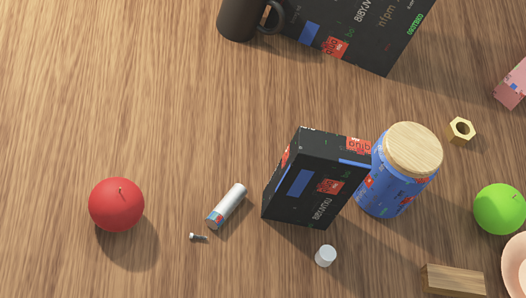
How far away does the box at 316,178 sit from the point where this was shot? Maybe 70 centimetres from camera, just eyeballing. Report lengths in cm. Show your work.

True size ≈ 10.6 cm
Edges: (275, 170), (356, 188)
Apparent size = √((356 - 275)² + (188 - 170)²) = 83 px
Focal length ≈ 760 px
Distance = focal length · true size / apparent size = 760 · 10.6 / 83 = 97.1 cm
